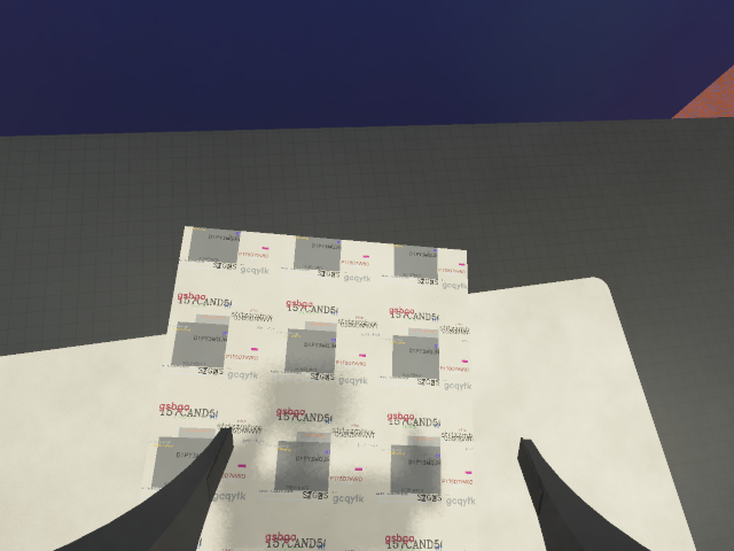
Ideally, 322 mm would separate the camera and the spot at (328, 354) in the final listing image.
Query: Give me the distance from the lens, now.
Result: Looks like 341 mm.
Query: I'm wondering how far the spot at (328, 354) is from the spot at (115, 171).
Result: Approximately 206 mm.
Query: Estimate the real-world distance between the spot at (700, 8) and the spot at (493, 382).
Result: ~682 mm
